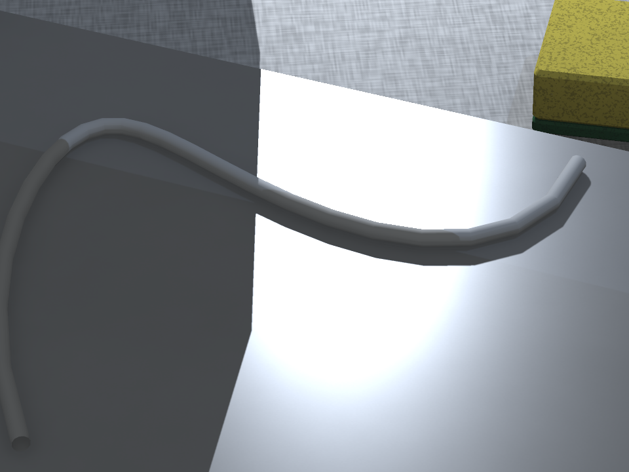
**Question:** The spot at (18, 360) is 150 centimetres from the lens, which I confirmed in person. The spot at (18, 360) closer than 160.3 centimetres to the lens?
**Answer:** yes

